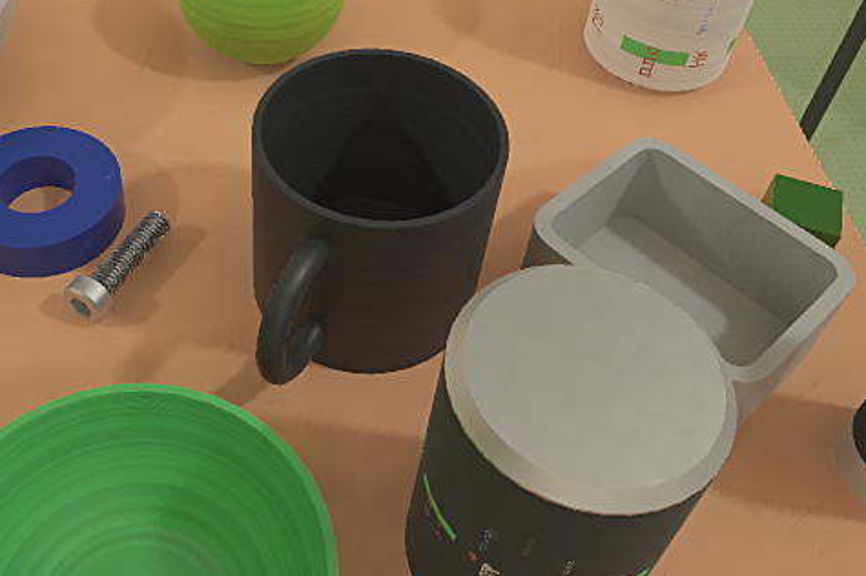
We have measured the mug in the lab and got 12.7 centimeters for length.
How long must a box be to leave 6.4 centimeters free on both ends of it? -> It works out to 25.5 centimeters.
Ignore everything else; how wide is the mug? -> 8.8 centimeters
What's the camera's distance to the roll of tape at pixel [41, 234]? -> That's 42.5 centimeters.
